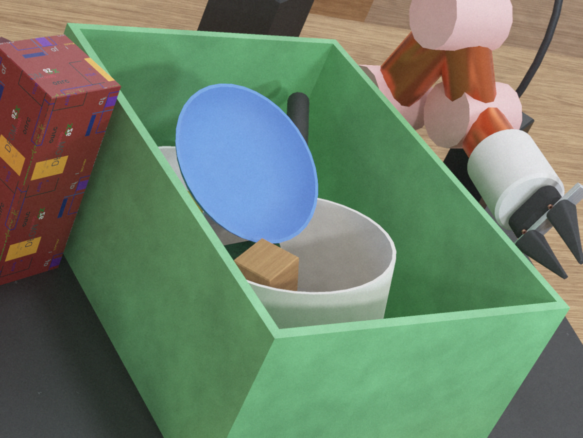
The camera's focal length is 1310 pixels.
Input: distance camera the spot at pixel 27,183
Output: Approximately 41.2 inches.
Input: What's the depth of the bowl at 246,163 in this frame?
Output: Approximately 45.2 inches.
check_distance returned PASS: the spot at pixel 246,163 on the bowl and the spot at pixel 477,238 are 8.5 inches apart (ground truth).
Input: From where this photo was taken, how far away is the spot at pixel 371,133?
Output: Approximately 50.4 inches.
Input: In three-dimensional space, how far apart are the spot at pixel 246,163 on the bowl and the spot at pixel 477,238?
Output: 8.5 inches.
